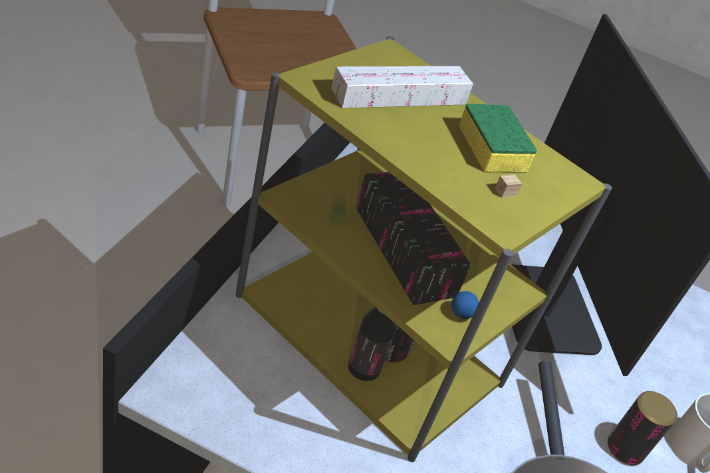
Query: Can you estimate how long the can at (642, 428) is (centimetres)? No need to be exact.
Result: 13 cm
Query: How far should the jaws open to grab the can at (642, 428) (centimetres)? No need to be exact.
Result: 6 cm
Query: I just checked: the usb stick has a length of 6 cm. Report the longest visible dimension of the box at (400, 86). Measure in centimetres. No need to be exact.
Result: 20 cm
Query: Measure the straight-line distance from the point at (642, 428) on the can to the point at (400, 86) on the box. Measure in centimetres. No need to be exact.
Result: 65 cm
